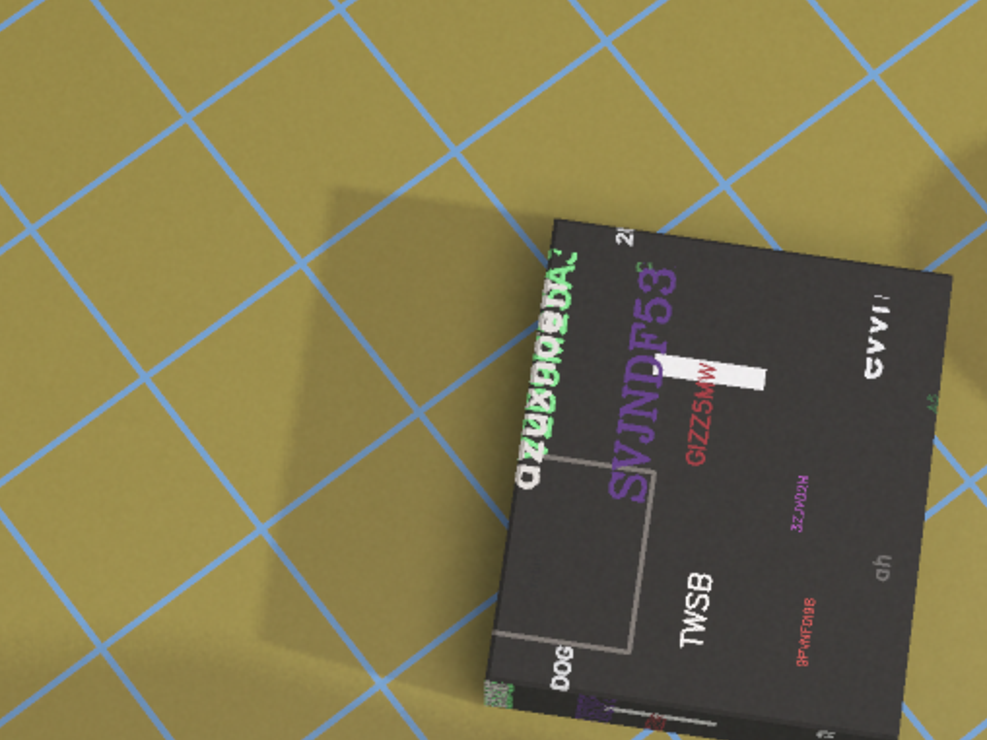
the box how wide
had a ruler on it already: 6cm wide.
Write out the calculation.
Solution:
Real size = 6.0 cm (your figure)
No estimate is needed, so the answer is 6.0 cm.
